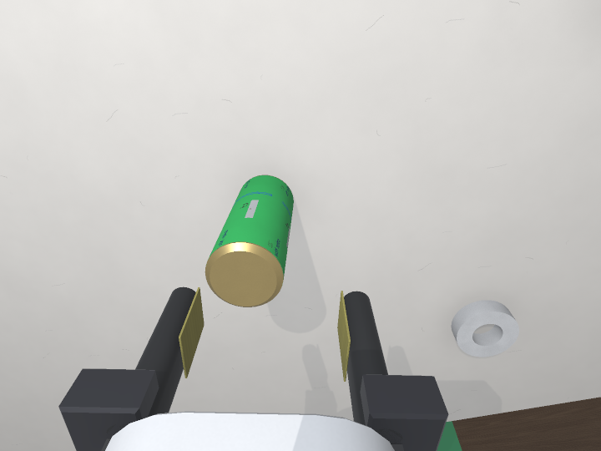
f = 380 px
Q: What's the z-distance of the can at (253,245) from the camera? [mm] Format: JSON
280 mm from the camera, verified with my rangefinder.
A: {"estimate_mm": 280}
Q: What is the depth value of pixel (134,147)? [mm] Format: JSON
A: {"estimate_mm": 404}
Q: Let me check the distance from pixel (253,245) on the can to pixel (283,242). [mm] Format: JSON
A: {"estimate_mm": 42}
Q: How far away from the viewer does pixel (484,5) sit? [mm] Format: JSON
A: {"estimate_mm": 332}
